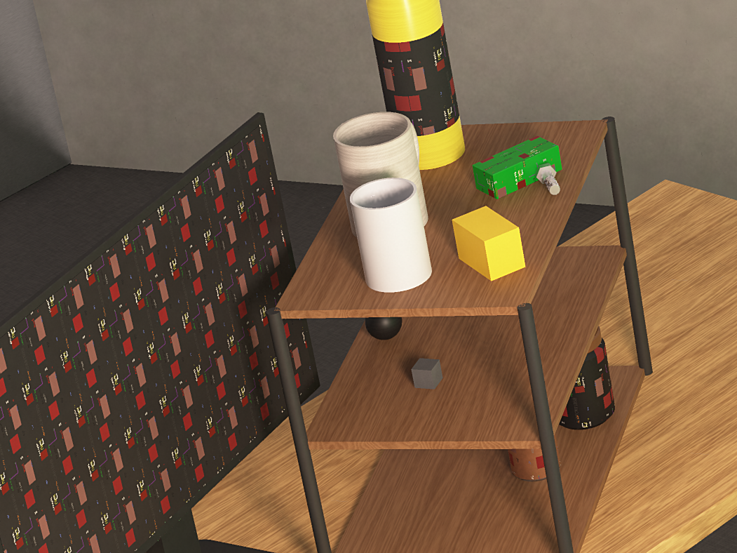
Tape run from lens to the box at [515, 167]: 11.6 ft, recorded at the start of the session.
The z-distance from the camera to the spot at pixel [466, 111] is 20 ft.
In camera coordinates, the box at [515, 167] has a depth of 11.6 ft.
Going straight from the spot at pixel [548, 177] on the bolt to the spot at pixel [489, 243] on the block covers 0.7 ft.
